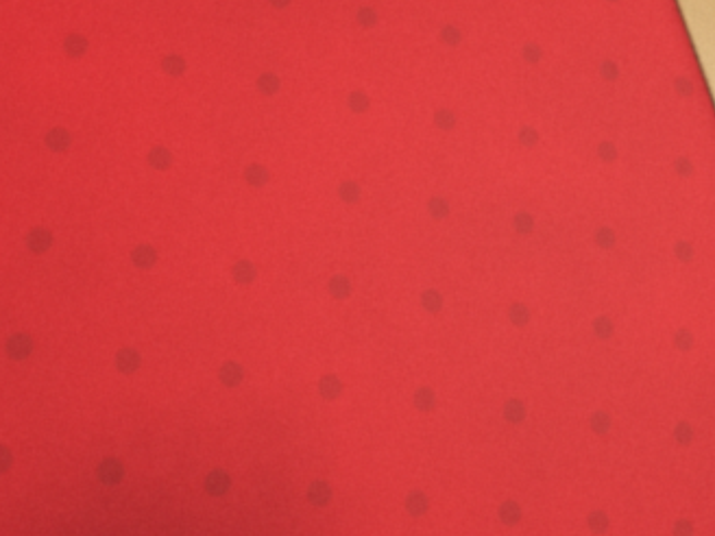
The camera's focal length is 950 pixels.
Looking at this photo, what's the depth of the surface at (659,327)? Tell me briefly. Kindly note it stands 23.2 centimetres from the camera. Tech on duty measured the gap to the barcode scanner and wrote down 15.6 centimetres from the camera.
The camera is 23.2 centimetres from the surface at (659,327).
